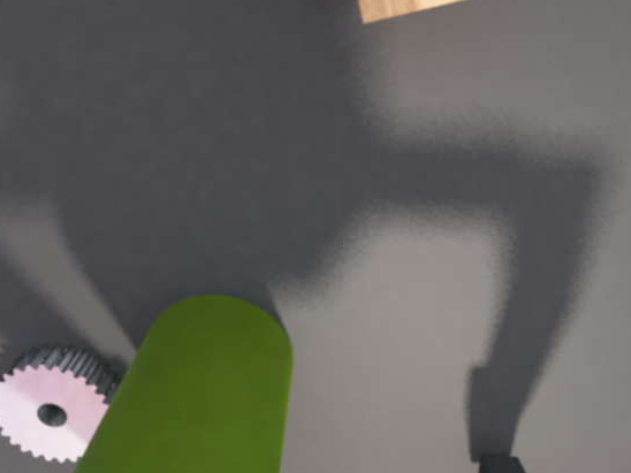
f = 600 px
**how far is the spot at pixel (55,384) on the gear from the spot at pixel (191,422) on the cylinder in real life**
5.7 centimetres

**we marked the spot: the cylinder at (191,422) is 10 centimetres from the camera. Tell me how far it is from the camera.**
10 centimetres

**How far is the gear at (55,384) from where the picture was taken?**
14.1 centimetres

